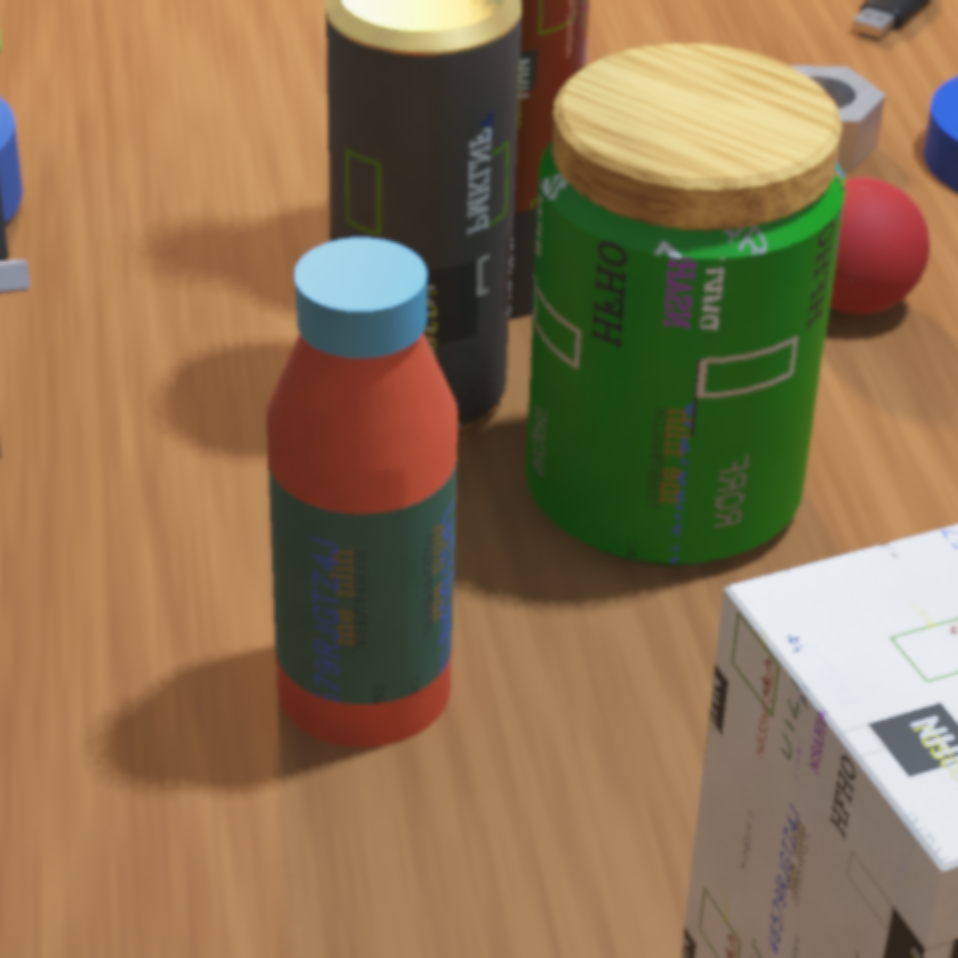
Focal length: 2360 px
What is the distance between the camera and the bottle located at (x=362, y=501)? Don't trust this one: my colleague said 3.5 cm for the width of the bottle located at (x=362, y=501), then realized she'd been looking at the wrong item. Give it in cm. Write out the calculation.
Real size ≈ 4.4 cm
Edges: (270, 493), (454, 493)
Size in the image = 454 - 270 = 184 px
Depth = focal length · real size / size in the image = 2360 · 4.4 / 184 = 56.4 cm
